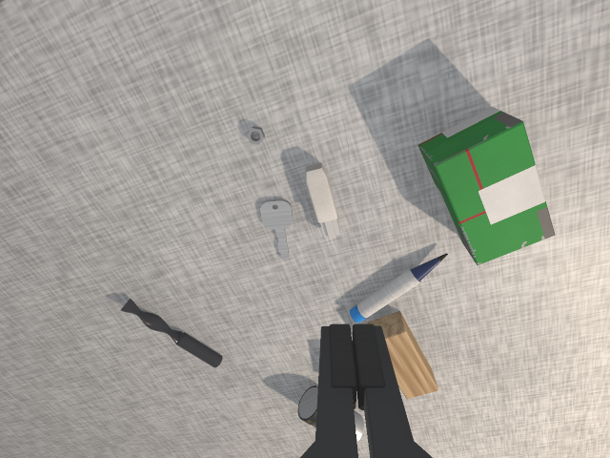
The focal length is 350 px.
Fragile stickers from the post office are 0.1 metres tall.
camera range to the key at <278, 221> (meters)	0.25
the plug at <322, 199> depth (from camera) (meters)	0.227
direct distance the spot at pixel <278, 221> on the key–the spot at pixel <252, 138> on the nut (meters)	0.062
